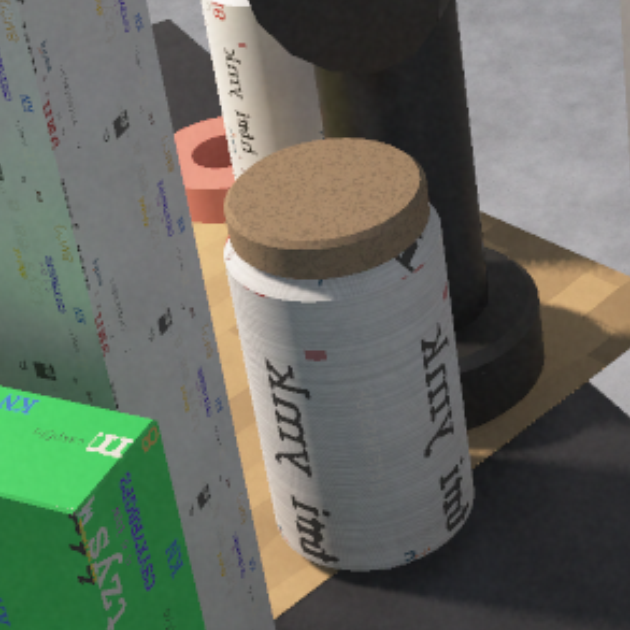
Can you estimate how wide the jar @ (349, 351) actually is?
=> 71 millimetres, roughly.
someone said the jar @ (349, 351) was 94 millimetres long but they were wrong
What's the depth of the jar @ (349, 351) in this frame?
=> Depth: 596 millimetres.
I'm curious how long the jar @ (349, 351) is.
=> Looks like 151 millimetres.
